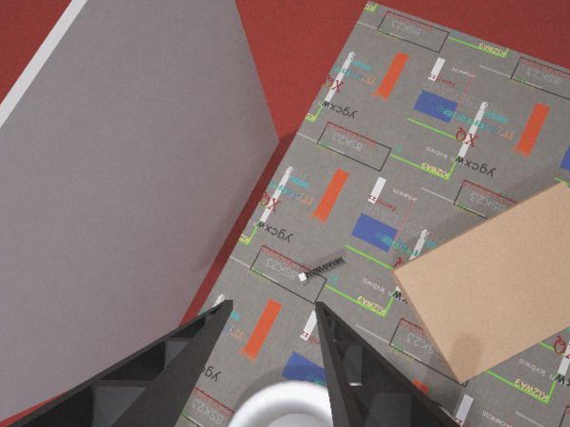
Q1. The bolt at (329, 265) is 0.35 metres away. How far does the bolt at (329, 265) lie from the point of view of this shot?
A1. 0.35 metres

